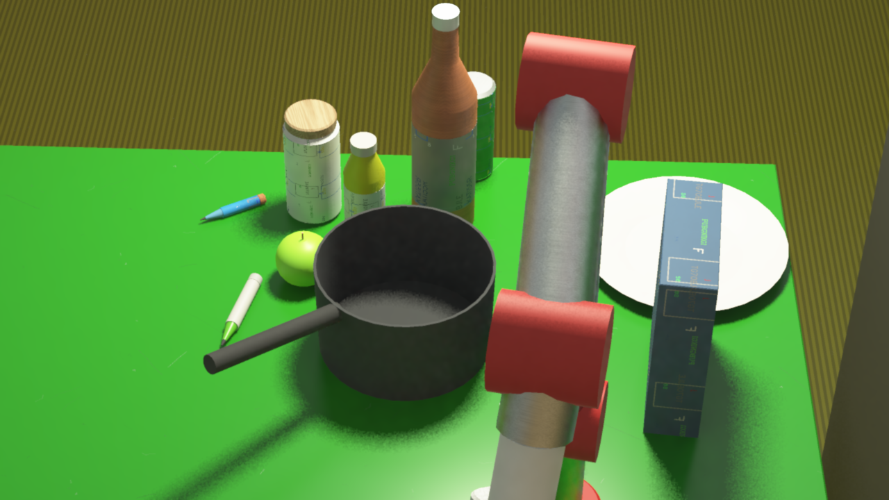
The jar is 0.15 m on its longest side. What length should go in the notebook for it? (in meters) 0.15 m
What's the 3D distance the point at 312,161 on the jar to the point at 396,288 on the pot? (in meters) 0.18 m
